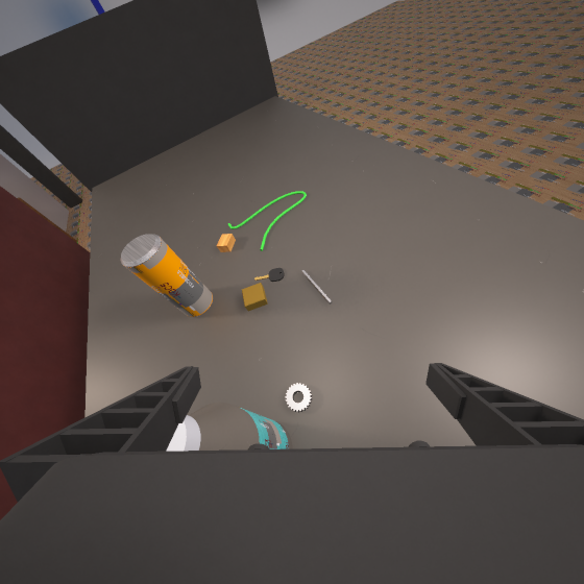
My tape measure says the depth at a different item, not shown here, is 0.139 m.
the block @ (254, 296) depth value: 0.353 m
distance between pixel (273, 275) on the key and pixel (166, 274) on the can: 0.154 m
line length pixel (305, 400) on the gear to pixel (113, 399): 0.273 m
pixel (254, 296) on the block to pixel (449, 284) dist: 0.265 m
